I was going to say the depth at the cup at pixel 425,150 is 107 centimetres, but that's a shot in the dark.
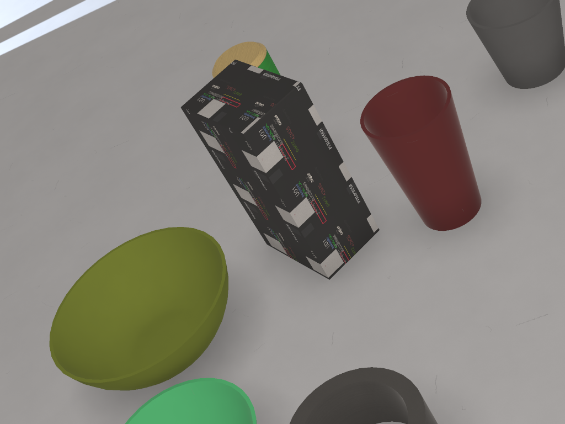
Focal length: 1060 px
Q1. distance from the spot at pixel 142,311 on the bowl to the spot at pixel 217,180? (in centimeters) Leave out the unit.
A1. 17.3

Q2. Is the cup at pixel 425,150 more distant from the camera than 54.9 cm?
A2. yes

